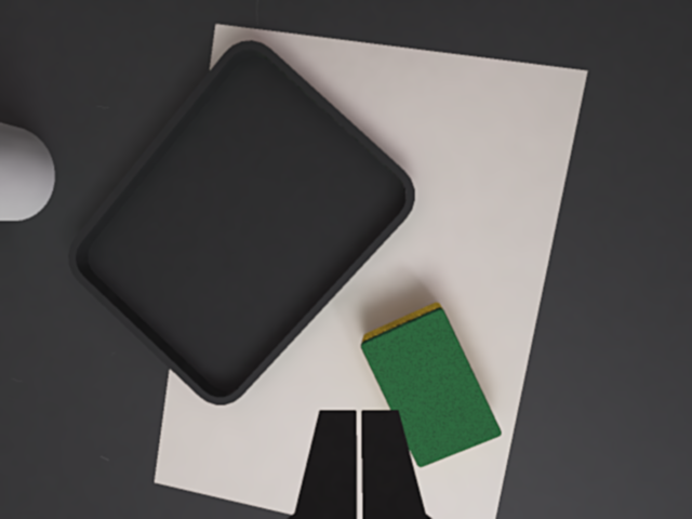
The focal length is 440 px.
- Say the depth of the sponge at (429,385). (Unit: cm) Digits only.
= 29.1
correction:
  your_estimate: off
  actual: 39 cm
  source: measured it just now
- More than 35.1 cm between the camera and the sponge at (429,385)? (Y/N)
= Y
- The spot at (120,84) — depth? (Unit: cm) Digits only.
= 44.1
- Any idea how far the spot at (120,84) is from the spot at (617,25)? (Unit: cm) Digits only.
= 46.8
